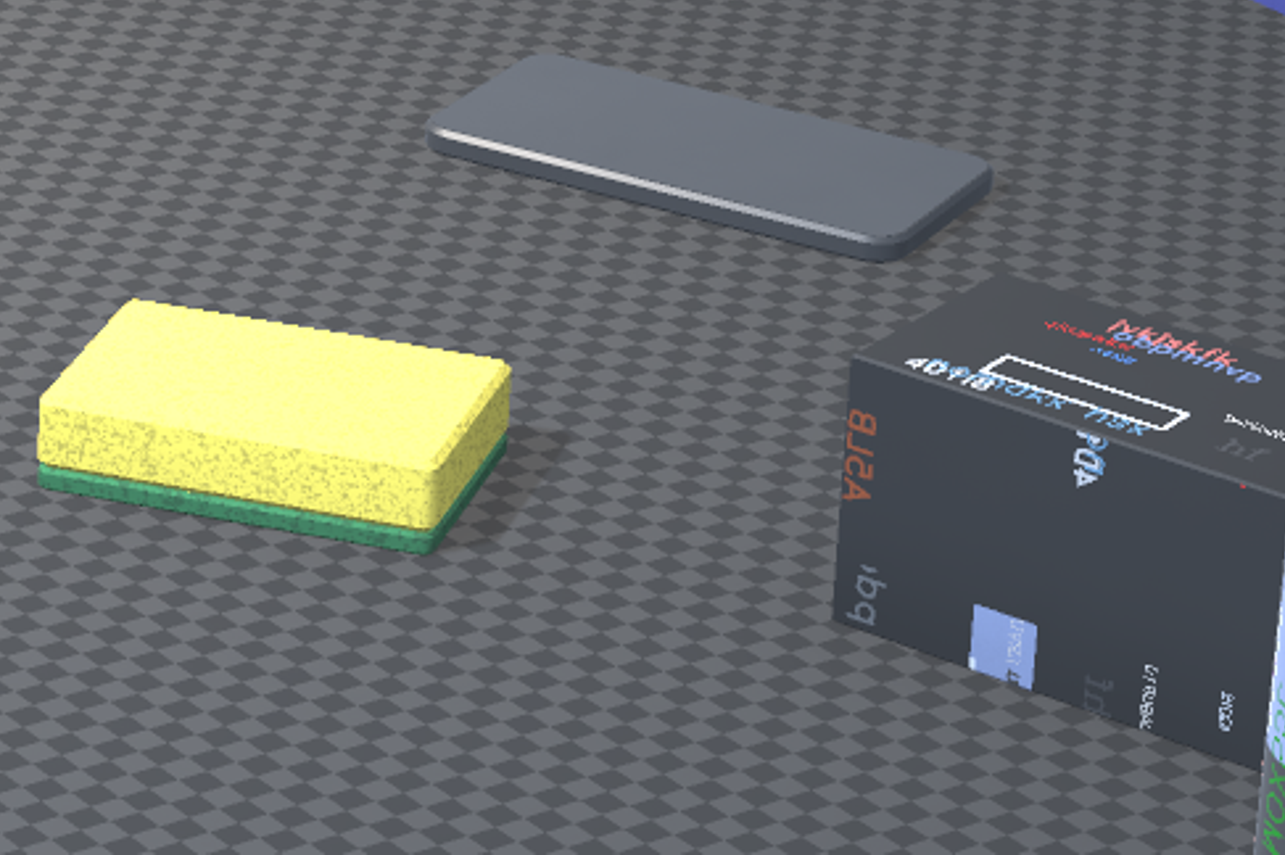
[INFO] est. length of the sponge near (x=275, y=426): 0.12 meters
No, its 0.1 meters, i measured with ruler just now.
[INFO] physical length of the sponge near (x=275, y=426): 0.1 meters
